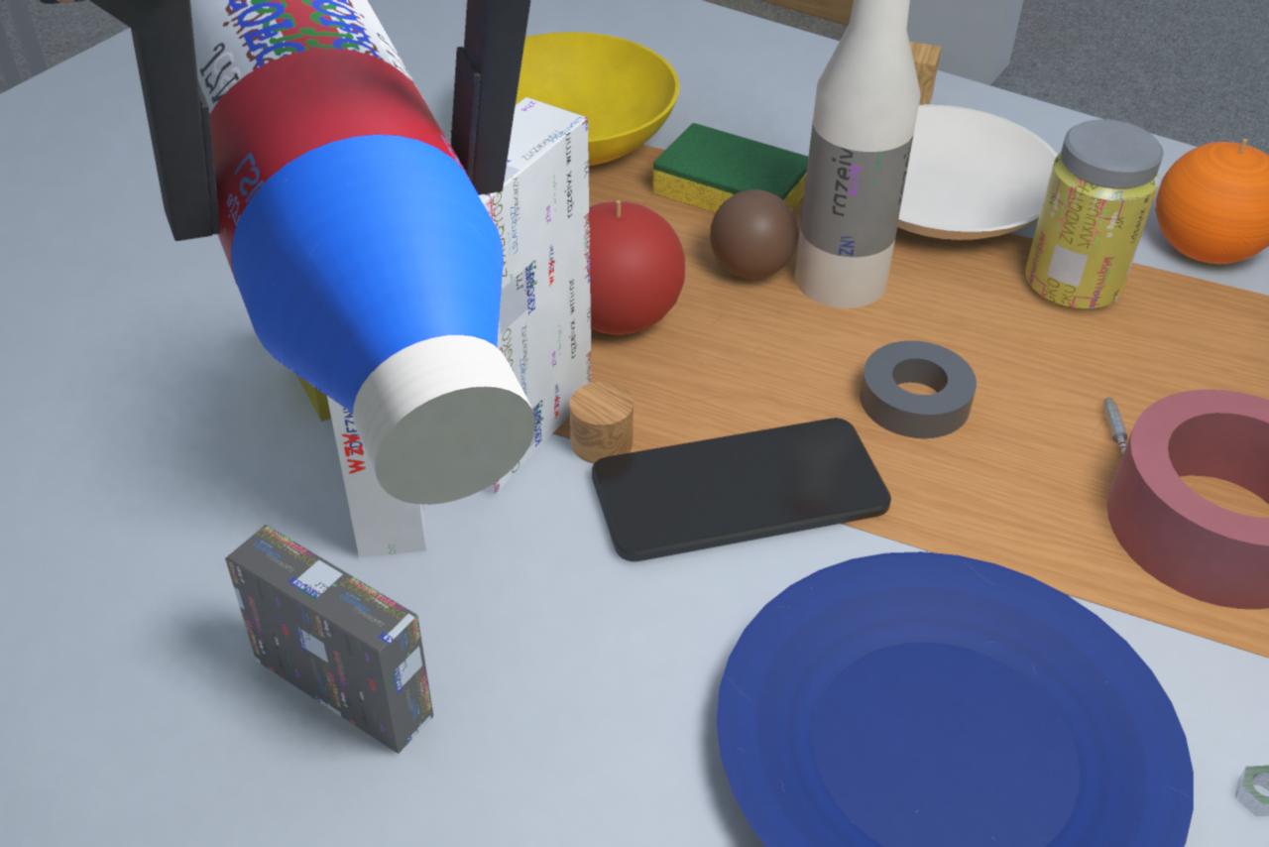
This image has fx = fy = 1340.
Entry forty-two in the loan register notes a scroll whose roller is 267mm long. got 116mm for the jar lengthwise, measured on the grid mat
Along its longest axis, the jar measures 116mm.
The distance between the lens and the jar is 796mm.
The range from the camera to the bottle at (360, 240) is 240mm.
